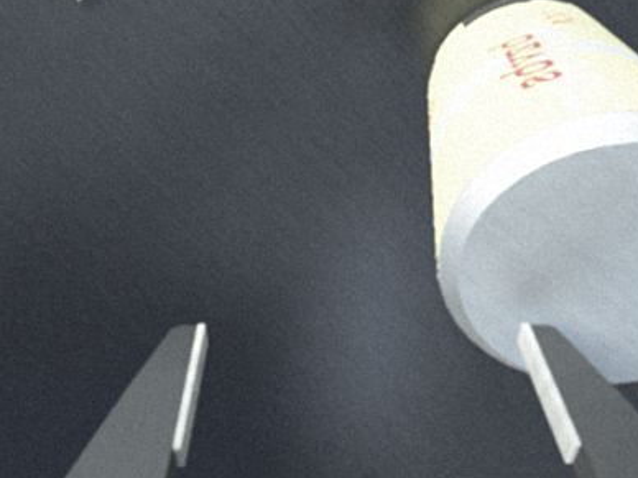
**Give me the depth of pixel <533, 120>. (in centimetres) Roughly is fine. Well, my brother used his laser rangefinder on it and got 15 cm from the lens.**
15 cm

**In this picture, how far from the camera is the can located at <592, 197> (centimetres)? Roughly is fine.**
around 15 cm

